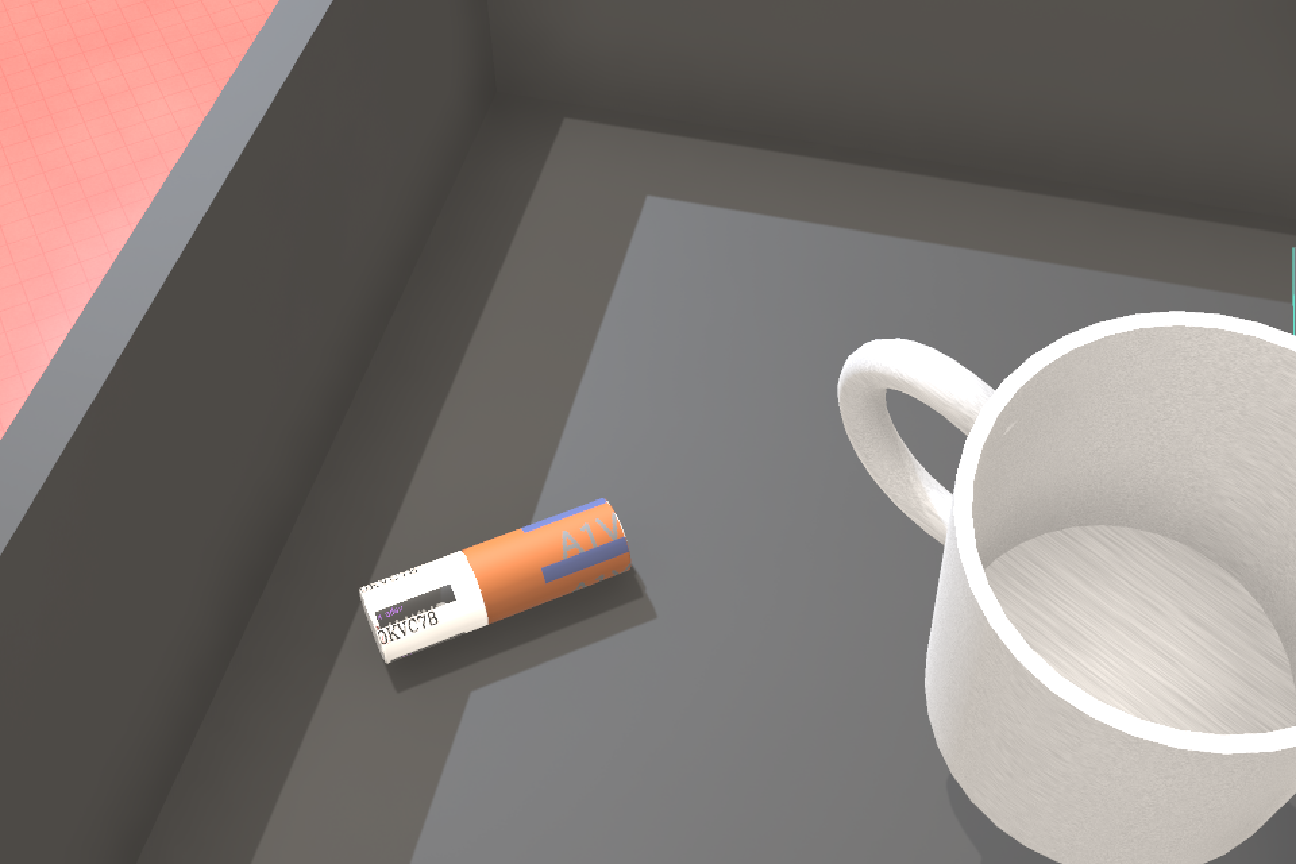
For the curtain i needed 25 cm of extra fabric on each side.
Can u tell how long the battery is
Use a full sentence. Along its longest axis, the battery measures 7 cm.
